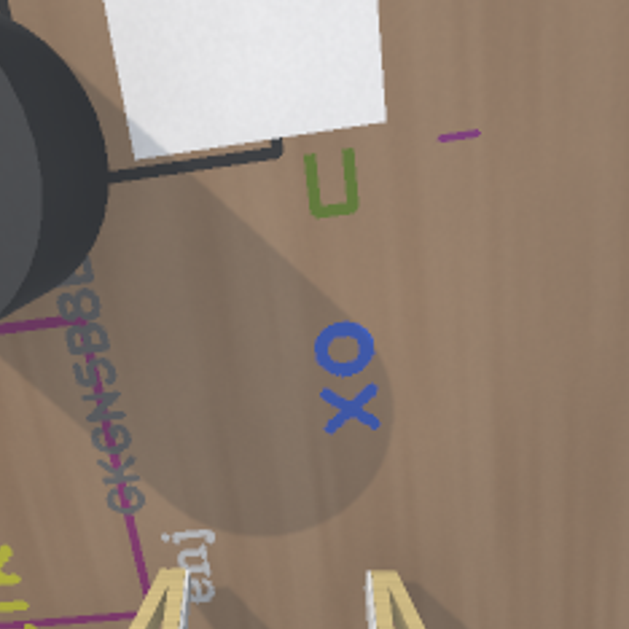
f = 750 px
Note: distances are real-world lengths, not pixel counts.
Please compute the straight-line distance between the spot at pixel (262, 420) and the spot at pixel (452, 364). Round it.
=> It comes to 0.03 m.
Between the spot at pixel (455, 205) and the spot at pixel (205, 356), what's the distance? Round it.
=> Roughly 0.04 m.
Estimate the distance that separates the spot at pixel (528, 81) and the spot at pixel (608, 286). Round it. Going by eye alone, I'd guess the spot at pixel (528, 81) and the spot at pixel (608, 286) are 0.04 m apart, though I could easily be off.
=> Around 0.03 m.
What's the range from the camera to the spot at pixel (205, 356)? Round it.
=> The spot at pixel (205, 356) sits about 0.11 m away.
